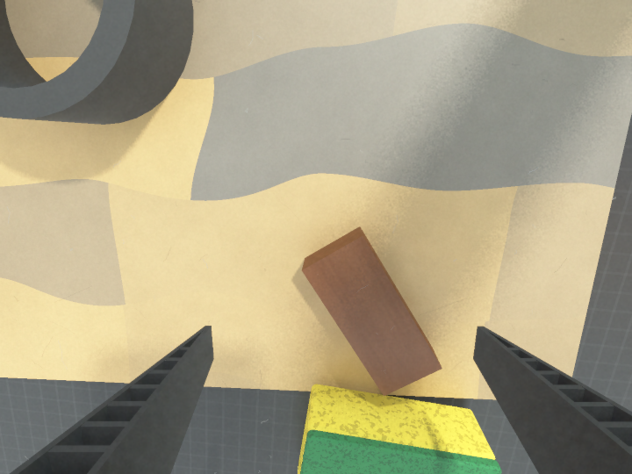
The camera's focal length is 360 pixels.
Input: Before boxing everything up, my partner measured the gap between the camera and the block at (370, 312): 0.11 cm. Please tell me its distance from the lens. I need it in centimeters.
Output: It looks closer to 17.2 cm, so I'd double-check that 0.11 cm.
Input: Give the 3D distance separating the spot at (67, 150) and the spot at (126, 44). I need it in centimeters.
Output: 8.6 cm
